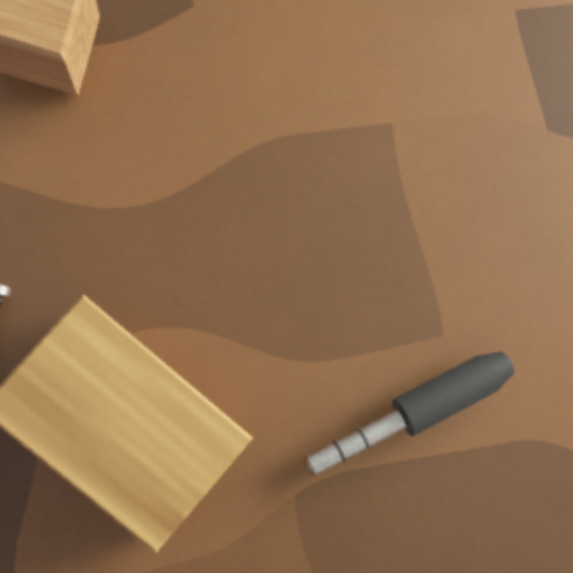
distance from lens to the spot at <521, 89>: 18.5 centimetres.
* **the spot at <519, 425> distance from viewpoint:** 17.3 centimetres.
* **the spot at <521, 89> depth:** 18.5 centimetres.
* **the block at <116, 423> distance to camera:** 13.7 centimetres.
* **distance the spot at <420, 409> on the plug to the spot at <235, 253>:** 5.6 centimetres.
